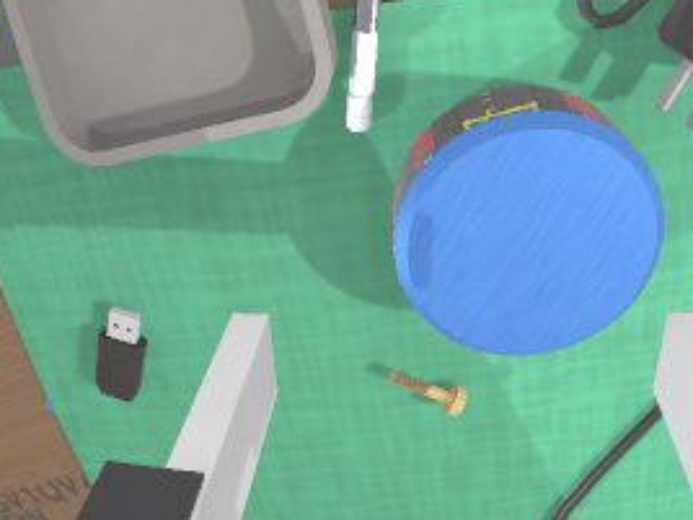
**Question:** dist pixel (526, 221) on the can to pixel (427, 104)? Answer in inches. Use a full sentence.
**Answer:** Taking depth into account, pixel (526, 221) on the can and pixel (427, 104) are 2 inches apart.

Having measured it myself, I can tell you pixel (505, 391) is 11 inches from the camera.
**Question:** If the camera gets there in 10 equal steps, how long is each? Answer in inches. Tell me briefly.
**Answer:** Going by the figure you gave, it's 1.1 inches.

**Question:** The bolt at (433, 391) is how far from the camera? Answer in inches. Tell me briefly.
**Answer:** The bolt at (433, 391) is at a depth of 10.7 inches.

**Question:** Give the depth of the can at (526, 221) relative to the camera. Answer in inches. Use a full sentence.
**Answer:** Seen from the camera, the can at (526, 221) lies at a depth of 8.1 inches.

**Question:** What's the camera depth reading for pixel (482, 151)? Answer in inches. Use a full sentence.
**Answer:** Relative to the camera, pixel (482, 151) sits at a depth of 7.7 inches.

